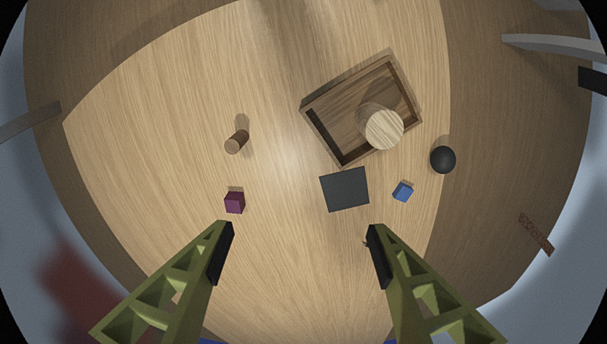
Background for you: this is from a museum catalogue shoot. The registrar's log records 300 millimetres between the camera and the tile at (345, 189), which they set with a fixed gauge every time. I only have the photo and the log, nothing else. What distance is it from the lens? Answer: 300 millimetres.
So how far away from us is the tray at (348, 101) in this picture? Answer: Approx. 240 millimetres.
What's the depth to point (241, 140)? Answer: Approx. 239 millimetres.
